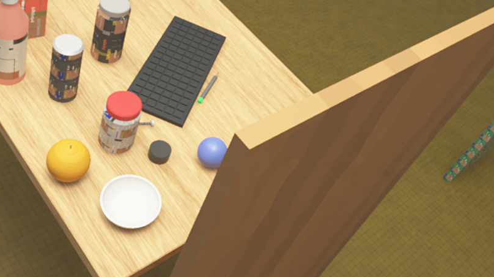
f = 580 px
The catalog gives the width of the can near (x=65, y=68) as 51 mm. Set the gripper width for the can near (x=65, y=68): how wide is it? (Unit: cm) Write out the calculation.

True size = 5.1 cm (given)
There's nothing to calculate: the width is 5.1 cm.
